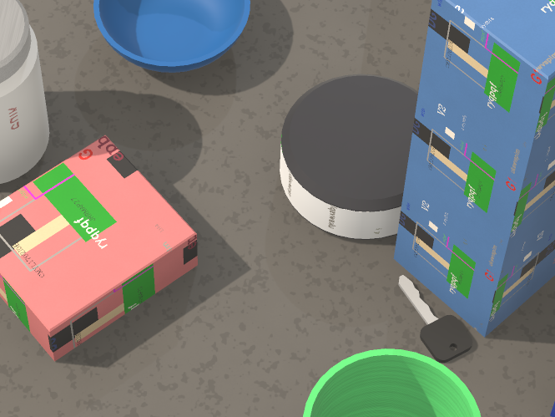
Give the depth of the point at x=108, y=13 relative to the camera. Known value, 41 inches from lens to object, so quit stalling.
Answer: 41 inches
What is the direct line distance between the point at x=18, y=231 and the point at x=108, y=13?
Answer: 6.5 inches
